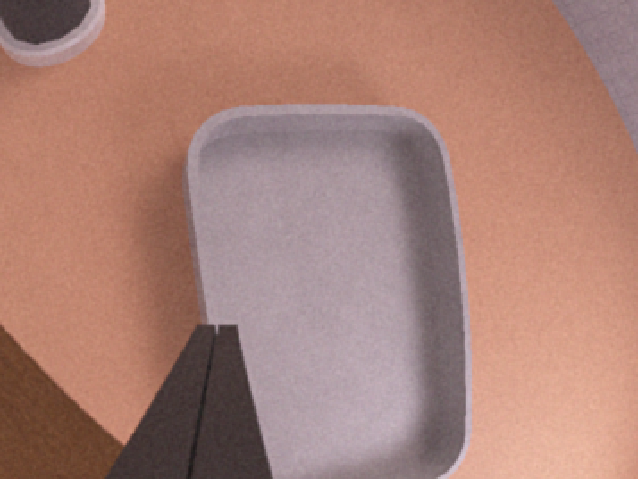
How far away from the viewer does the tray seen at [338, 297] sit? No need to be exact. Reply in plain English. The camera is 32 cm from the tray seen at [338, 297].
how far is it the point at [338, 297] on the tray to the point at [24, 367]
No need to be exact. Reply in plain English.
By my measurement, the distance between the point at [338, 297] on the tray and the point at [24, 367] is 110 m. It looks closer to 110 cm, so I'd double-check that 110 m.
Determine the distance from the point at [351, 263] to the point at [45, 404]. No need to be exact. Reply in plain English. It comes to 112 cm.
